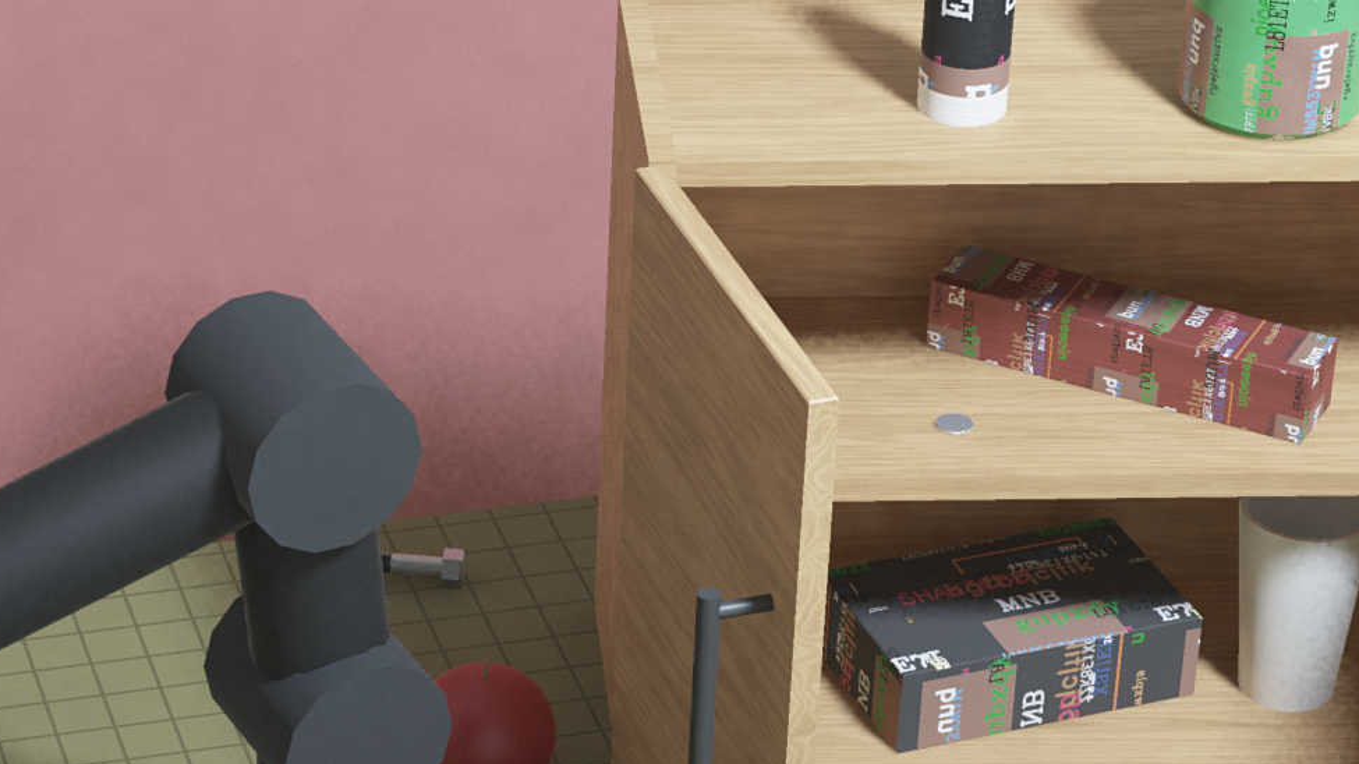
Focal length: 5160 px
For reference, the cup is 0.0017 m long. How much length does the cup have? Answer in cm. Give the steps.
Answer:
0.0017 m can't be right, so I'll go by the picture.
Distance from the camera ≈ 265.0 cm
Endpoints: (1308, 497), (1308, 710)
Size in the image = 710 - 497 = 213 px
True size = distance from the camera × size in the image / focal length = 265.0 × 213 / 5160 = 10.9 cm
